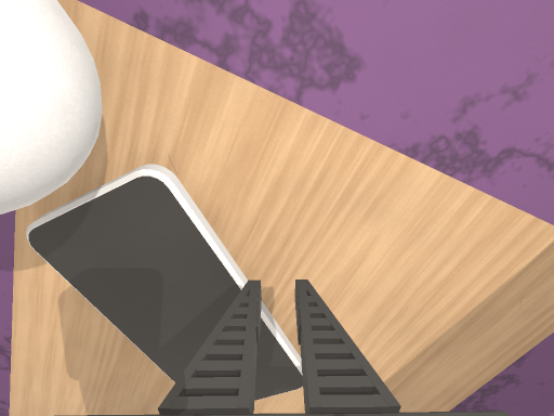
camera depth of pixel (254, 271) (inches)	5.6
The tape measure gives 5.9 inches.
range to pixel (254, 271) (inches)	5.9
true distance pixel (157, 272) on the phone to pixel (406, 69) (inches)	5.1
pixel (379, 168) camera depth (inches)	4.8
